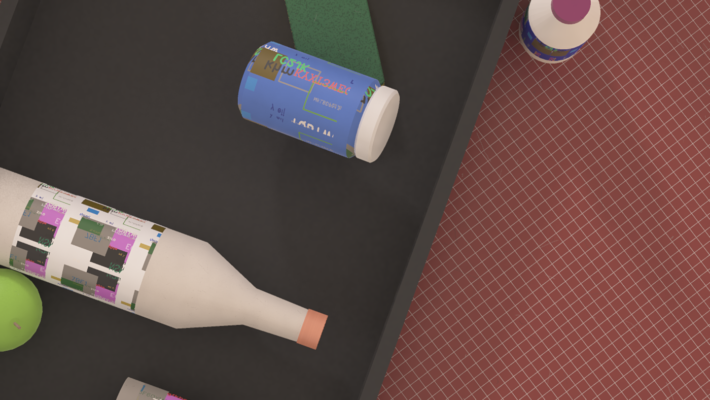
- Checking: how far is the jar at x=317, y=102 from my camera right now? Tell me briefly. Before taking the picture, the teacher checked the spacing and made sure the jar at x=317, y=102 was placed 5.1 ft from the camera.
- Based on your figure, 5.1 ft.
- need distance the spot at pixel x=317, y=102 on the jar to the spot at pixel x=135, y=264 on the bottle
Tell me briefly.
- I get 0.8 ft.
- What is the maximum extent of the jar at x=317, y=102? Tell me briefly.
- It's 0.5 ft long.
